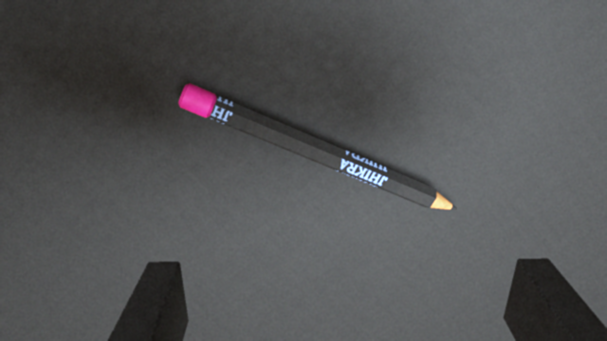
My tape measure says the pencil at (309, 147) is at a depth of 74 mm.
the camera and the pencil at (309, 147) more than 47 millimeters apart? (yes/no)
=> Yes
